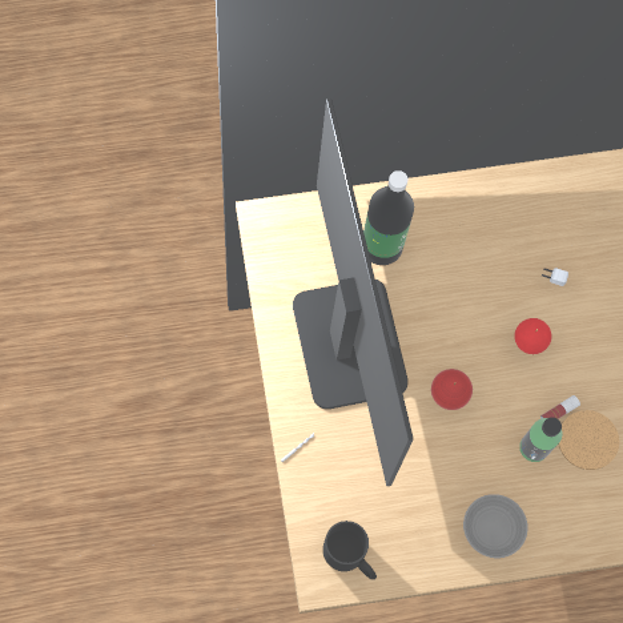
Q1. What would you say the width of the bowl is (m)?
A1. 0.11 metres

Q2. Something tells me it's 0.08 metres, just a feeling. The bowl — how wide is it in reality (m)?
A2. 0.11 metres

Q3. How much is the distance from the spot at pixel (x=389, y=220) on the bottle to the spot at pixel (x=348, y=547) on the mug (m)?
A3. 0.56 metres

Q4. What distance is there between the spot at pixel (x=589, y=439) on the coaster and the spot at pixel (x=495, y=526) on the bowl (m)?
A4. 0.23 metres

